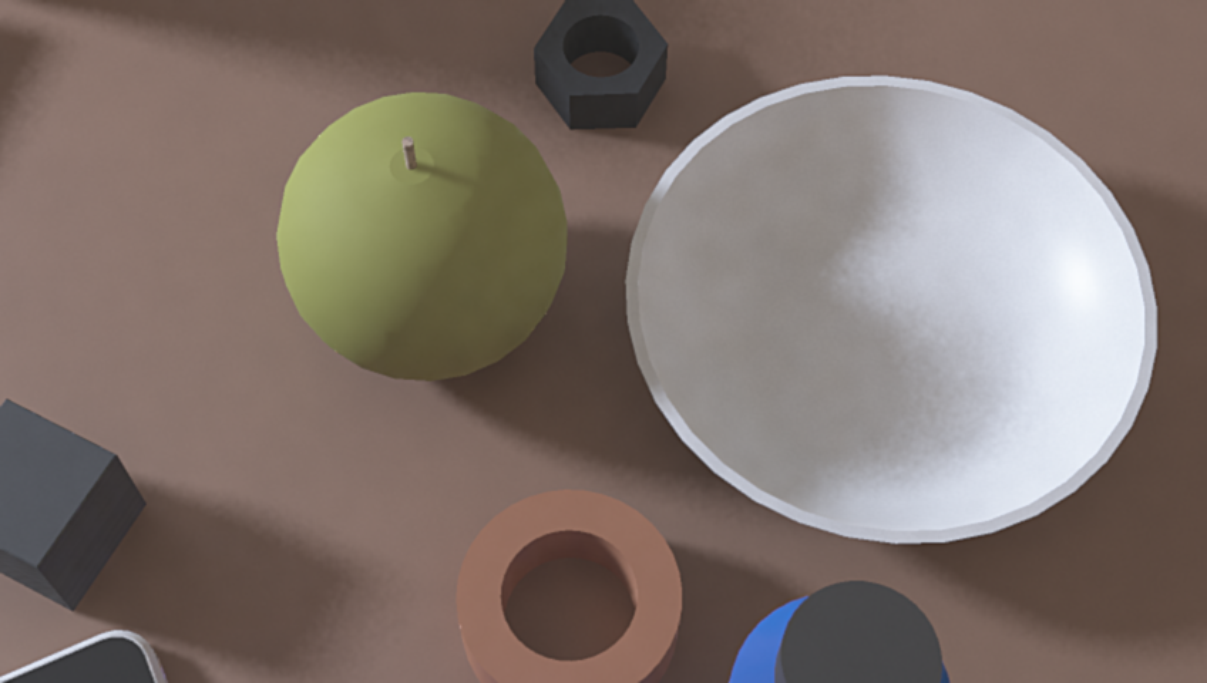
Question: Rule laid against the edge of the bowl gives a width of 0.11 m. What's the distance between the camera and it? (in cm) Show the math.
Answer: Actual size = 11.0 cm (from the question)
Edge pixels: (628, 310), (1155, 310)
Size in the image = 1155 − 628 = 527 px
Focal length ≈ 1770 px
Distance from the camera = focal length × actual size ÷ size in the image = 1770 × 11.0 ÷ 527 = 36.9 cm
